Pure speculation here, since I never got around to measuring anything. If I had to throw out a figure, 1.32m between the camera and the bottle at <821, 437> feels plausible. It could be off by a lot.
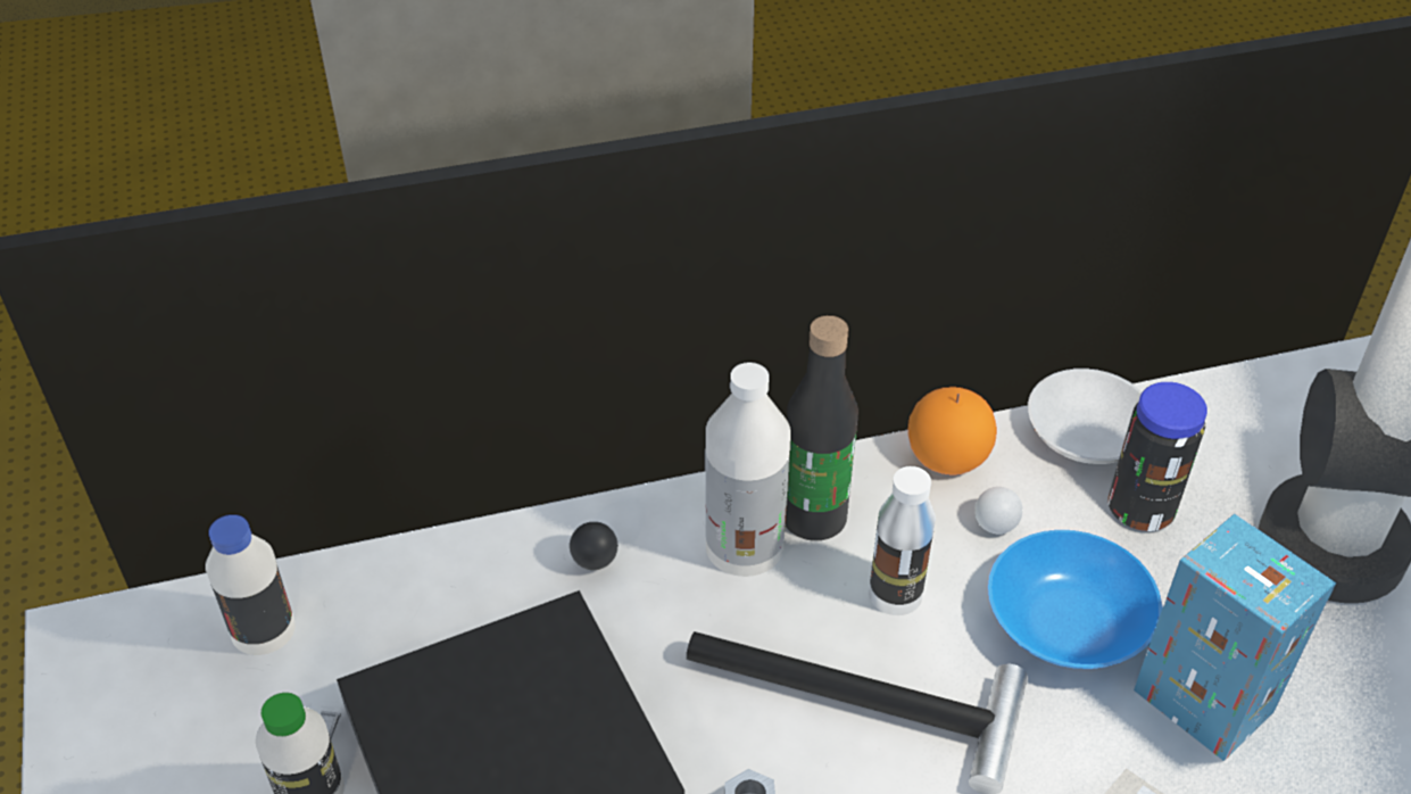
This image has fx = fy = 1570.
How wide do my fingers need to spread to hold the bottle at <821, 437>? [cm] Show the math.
Distance from the camera ≈ 131.1 cm
Opposite edges: (790, 428), (855, 429)
Apparent size = √((855 − 790)² + (429 − 428)²) = 65 px
Actual size = distance from the camera × apparent size ÷ focal length = 131.1 × 65 ÷ 1570 = 5.4 cm
